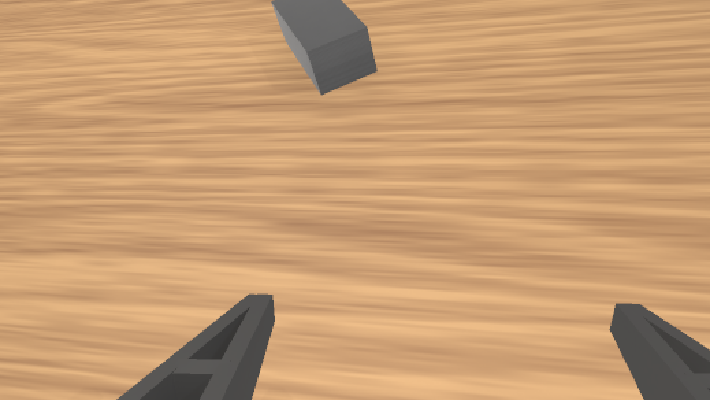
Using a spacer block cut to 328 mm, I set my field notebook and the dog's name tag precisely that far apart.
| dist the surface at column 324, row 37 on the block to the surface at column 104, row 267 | 187 mm |
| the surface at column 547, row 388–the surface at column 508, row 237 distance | 71 mm |
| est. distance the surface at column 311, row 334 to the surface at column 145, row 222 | 133 mm |
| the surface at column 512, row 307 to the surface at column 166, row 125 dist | 266 mm |
